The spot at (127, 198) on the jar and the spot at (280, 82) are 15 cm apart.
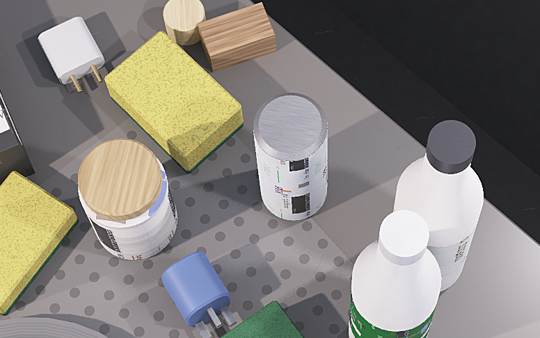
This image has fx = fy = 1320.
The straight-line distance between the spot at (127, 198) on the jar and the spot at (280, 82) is 15 cm.
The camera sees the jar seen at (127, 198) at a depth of 70.3 cm.
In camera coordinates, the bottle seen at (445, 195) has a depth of 63.7 cm.
